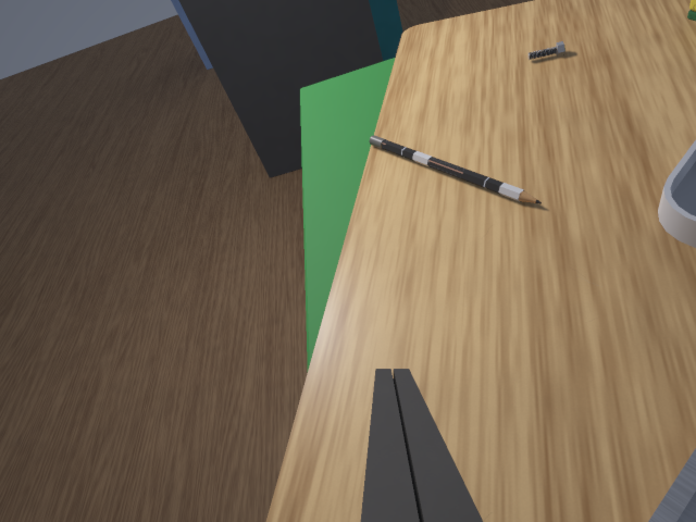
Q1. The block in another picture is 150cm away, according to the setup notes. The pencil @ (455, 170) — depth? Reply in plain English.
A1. Measured from the camera, the pencil @ (455, 170) is 31cm away.

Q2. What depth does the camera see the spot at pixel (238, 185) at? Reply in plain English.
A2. The camera sees the spot at pixel (238, 185) at a depth of 207.1cm.

